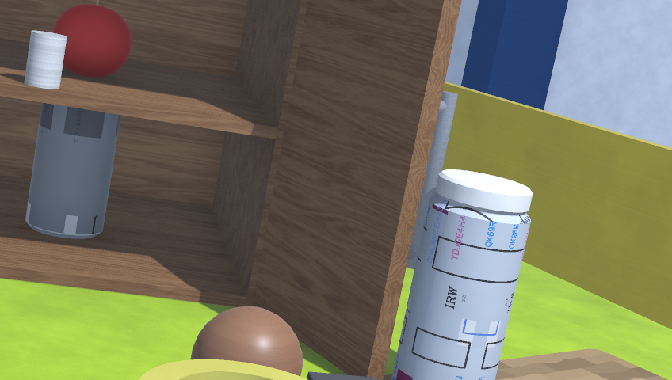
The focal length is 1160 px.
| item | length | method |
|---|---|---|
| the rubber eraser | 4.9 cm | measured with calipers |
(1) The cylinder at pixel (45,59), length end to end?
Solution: 4 cm
